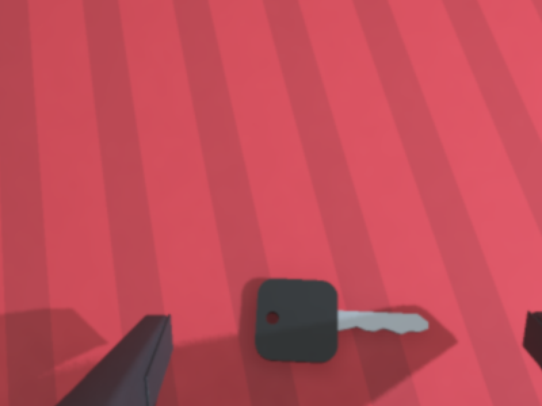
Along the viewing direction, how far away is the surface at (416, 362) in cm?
About 16.2 cm
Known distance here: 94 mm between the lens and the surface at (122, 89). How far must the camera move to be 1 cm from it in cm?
8.4 cm
